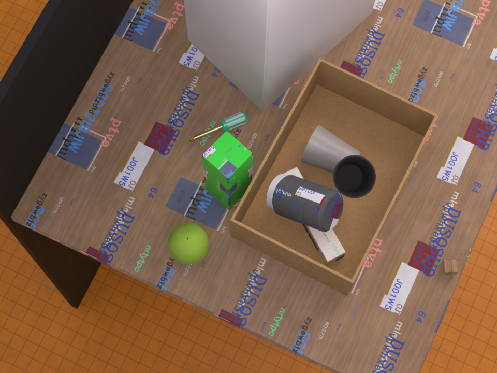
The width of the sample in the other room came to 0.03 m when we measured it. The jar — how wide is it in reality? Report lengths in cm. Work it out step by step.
Depth ≈ 199.1 cm
Edge pixels: (297, 221), (311, 182)
Apparent size = √((311 - 297)² + (221 - 182)²) = 41 px
Focal length ≈ 1050 px
True size = depth × apparent size / focal length = 199.1 × 41 / 1050 = 7.8 cm
